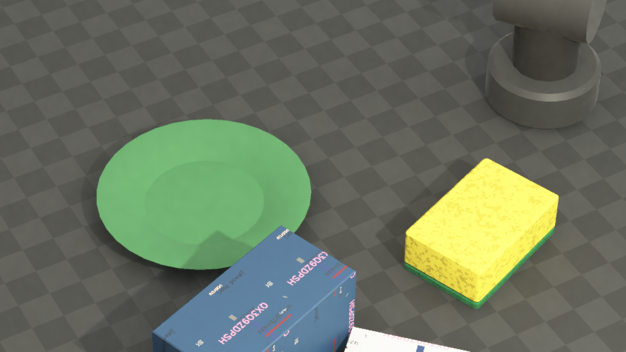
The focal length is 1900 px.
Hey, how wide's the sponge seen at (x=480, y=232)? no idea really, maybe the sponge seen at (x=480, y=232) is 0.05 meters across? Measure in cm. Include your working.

Depth ≈ 130.5 cm
Endpoints: (444, 195), (518, 269)
Size in pixels = √((518 − 444)² + (269 − 195)²) = 105 px
Physical size = depth × size in pixels / focal length = 130.5 × 105 / 1900 = 7.2 cm
